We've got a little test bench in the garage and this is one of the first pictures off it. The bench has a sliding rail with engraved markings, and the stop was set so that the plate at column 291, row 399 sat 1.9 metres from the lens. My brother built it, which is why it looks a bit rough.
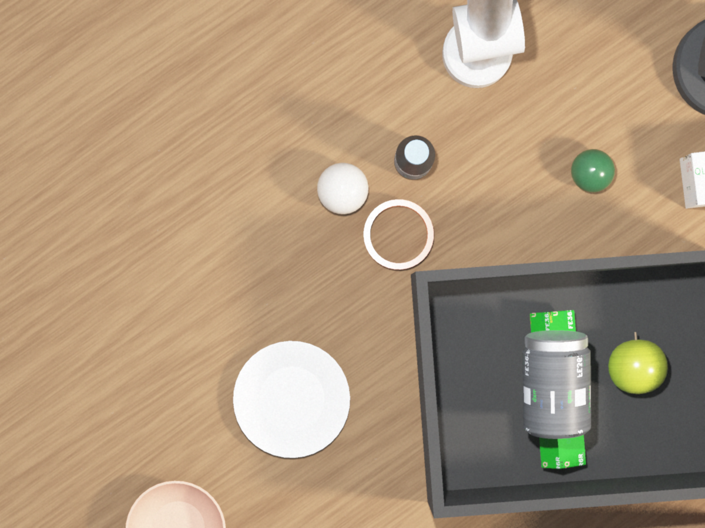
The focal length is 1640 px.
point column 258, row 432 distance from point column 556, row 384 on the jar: 0.4 metres
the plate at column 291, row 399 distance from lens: 1.9 metres
